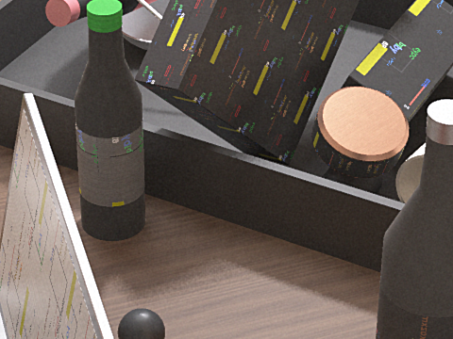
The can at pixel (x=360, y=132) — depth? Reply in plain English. Roughly 141 centimeters from the viewpoint.
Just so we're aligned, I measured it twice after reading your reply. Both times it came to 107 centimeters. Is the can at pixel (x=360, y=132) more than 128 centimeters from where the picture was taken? nope
